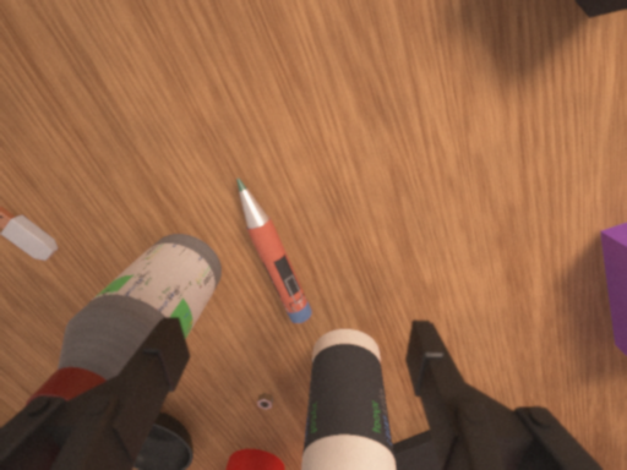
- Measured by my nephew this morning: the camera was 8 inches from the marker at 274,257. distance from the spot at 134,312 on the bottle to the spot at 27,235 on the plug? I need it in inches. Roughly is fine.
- Straight line: 5 inches.
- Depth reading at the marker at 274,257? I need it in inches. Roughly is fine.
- That's 8 inches.
